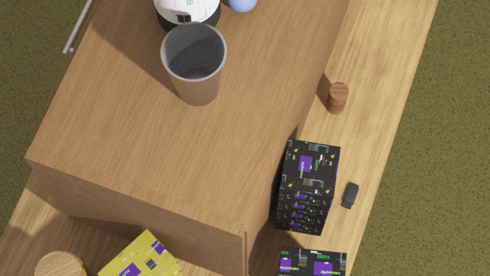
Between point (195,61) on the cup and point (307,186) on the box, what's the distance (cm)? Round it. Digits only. 23
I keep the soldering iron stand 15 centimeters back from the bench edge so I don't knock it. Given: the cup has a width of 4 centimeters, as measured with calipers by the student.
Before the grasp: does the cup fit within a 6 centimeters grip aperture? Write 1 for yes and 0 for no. 1
